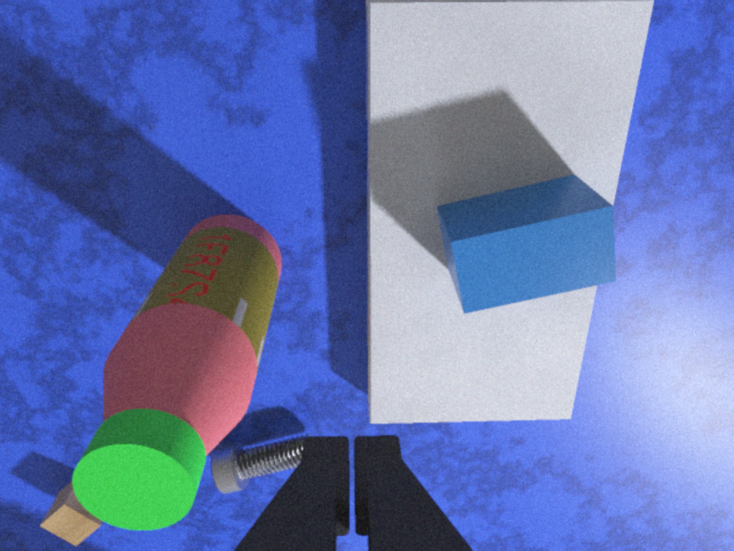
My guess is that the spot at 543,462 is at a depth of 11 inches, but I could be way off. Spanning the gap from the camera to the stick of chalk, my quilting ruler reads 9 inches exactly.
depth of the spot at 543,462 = 13 inches
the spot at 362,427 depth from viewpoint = 12 inches
